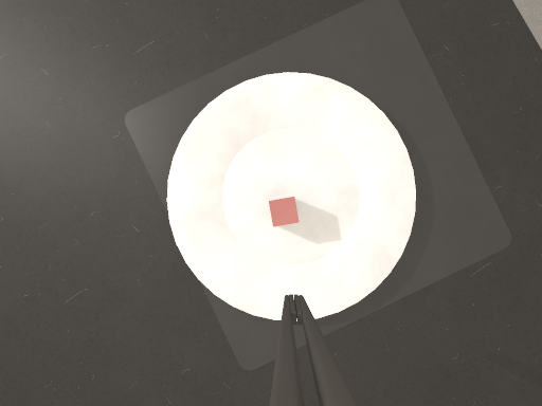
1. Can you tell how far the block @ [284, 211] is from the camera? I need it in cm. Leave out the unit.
20.1
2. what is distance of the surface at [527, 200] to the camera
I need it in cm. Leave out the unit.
23.4
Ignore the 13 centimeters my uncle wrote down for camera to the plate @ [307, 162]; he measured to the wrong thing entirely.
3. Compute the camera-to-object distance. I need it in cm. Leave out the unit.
22.8
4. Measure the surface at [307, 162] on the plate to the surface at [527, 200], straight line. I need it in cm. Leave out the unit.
25.3
